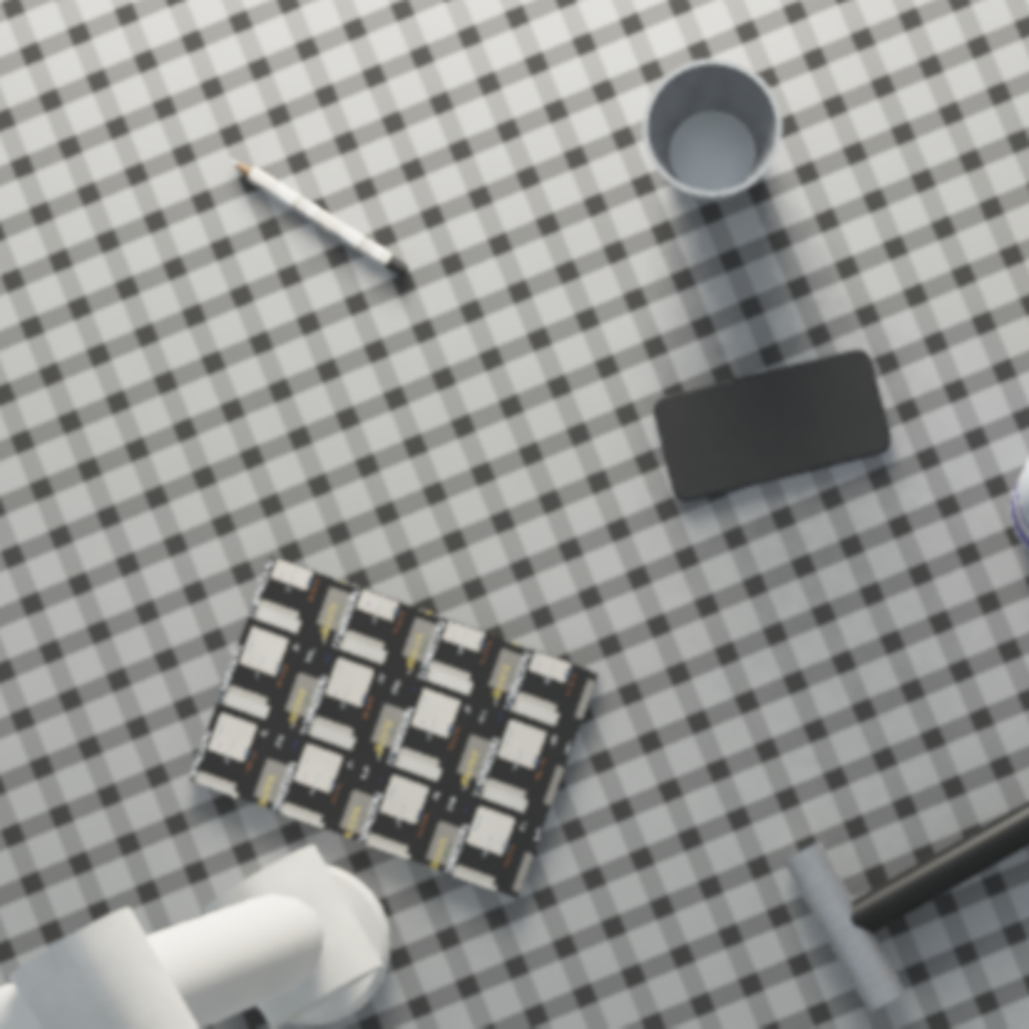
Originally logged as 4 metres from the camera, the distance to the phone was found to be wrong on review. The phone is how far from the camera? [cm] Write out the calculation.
True size ≈ 6.9 cm
Edge pixels: (759, 372), (784, 476)
Apparent size = √((784 − 759)² + (476 − 372)²) = 107 px
Focal length ≈ 6140 px
Depth = focal length × true size ÷ apparent size = 6140 × 6.9 ÷ 107 = 395.9 cm
